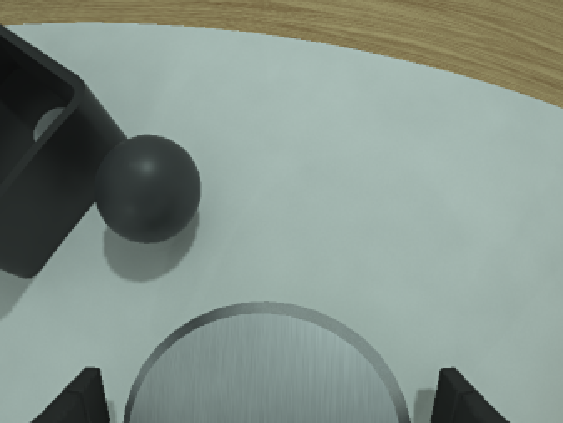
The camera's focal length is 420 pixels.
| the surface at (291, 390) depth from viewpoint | 4.1 inches |
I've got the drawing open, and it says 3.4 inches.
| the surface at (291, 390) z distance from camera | 3.4 inches |
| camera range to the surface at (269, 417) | 3.3 inches |
